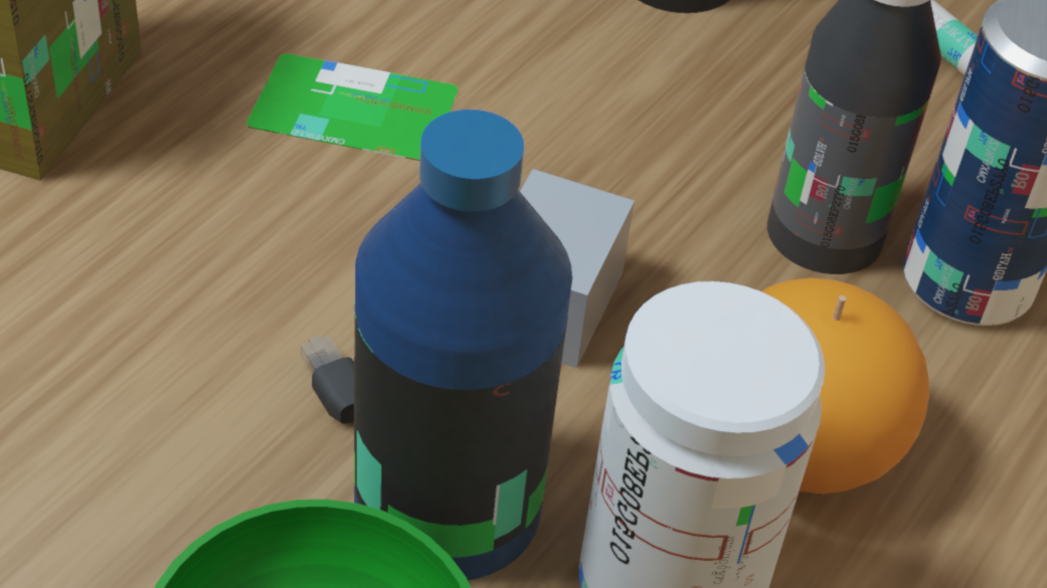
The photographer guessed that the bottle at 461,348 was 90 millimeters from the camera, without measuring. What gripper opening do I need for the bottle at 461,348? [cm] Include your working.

Distance from the camera ≈ 51.9 cm
Opposite edges: (354, 329), (561, 355)
Span in the image = √((561 − 354)² + (355 − 329)²) = 209 px
Focal length ≈ 1670 px
Actual span = distance from the camera × span in the image ÷ focal length = 51.9 × 209 ÷ 1670 = 6.5 cm
